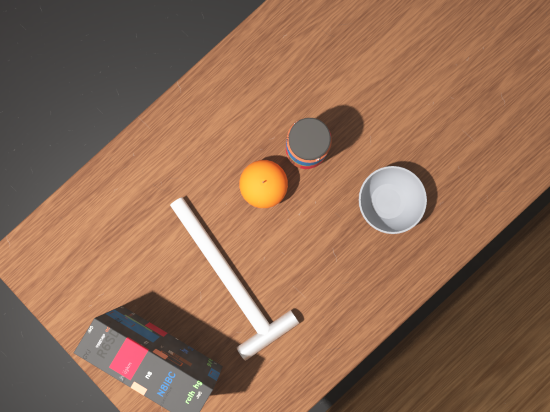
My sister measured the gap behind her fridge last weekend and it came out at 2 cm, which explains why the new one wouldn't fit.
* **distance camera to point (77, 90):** 199 cm
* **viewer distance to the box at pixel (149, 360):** 96 cm
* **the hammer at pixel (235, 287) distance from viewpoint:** 110 cm
